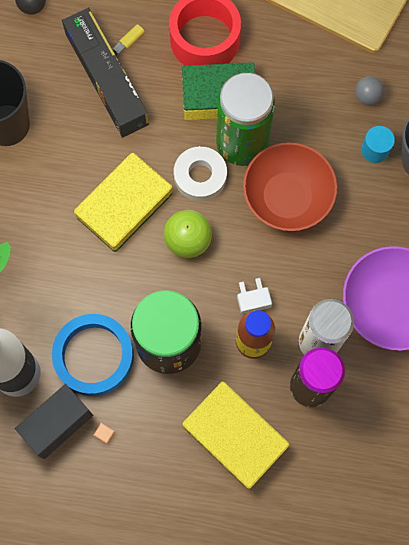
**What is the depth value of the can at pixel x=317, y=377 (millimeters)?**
Seen from the camera, the can at pixel x=317, y=377 lies at a depth of 1142mm.

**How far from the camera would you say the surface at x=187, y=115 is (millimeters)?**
The surface at x=187, y=115 is at a depth of 1353mm.

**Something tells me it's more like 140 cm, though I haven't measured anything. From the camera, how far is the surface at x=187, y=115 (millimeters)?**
The range from the camera to the surface at x=187, y=115 is 1353mm.

